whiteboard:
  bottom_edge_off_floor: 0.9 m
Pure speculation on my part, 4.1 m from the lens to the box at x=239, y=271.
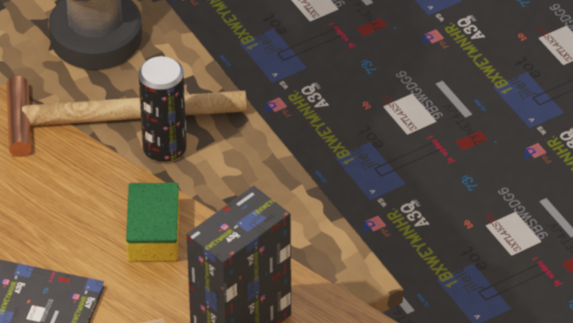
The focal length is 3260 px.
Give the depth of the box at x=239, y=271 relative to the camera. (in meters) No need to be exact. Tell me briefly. The camera is separated from the box at x=239, y=271 by 3.6 m.
